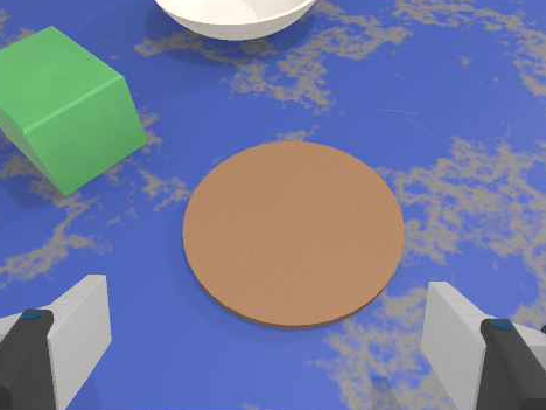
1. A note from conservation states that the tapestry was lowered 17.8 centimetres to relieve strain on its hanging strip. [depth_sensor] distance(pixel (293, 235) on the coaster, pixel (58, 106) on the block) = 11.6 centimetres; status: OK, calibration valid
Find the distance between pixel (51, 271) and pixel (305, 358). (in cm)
11.6 centimetres
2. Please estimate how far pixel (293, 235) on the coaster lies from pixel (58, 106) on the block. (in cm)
11.6 centimetres
